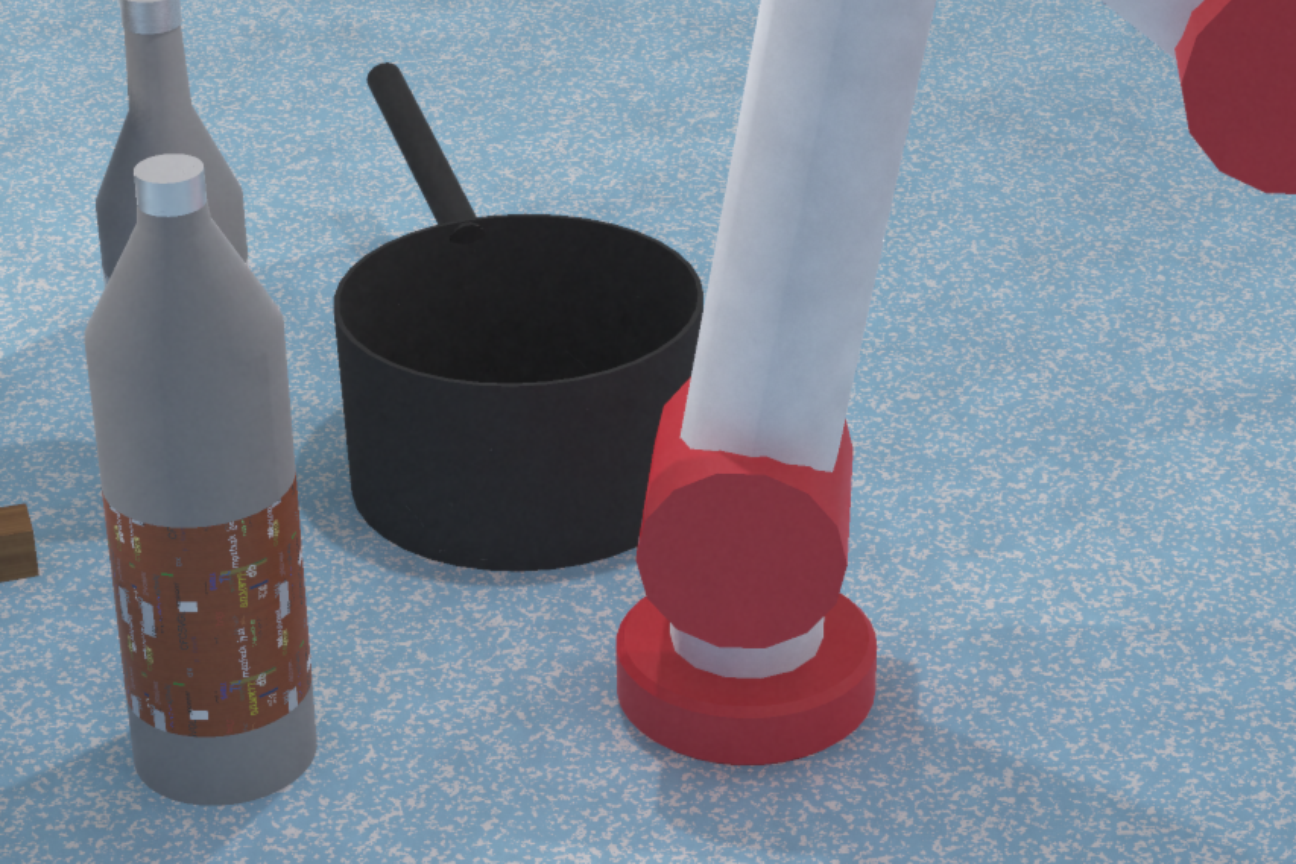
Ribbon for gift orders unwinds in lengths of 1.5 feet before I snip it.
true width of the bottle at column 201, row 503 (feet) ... 0.3
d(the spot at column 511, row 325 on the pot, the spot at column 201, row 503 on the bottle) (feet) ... 1.4
